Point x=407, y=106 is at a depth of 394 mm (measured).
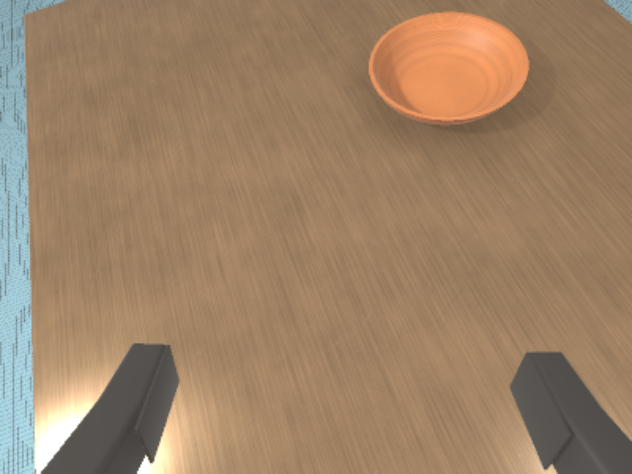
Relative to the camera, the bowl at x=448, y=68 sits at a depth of 413 mm.
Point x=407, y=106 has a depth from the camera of 394 mm.
